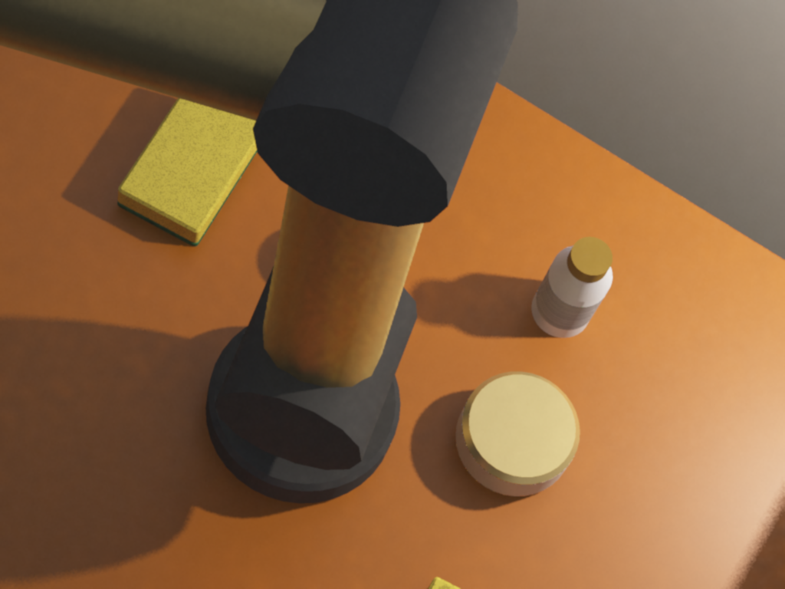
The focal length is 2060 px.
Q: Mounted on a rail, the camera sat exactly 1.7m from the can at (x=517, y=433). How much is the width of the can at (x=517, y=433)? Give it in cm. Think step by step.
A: Distance from the camera = 170.0 cm (as stated)
Endpoints: (465, 406), (570, 461)
Size in the image = sqrt((570 - 465)**2 + (461 - 406)**2) = 119 px
Physical size = distance from the camera * size in the image / focal length = 170.0 * 119 / 2060 = 9.8 cm
